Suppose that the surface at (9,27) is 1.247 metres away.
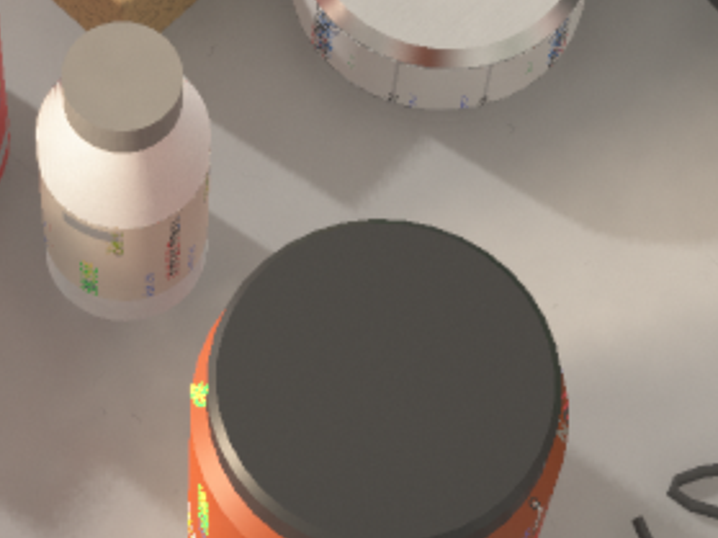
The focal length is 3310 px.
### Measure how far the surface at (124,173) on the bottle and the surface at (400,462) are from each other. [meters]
approx. 0.176 metres

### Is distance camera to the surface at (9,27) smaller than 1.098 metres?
no

